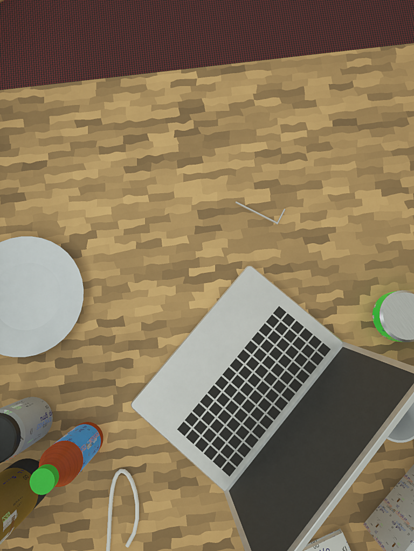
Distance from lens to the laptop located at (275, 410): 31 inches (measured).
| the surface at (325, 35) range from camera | 80.3 inches |
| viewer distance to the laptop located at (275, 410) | 31 inches |
